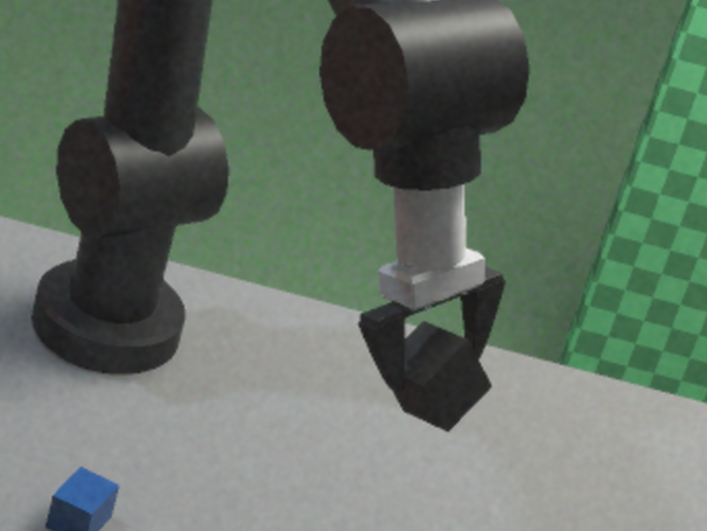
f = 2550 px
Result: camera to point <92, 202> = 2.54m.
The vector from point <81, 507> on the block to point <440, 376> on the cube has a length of 0.39m.
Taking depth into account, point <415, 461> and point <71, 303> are 0.39m apart.
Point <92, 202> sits 2.54m from the camera.
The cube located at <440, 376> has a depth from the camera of 2.21m.
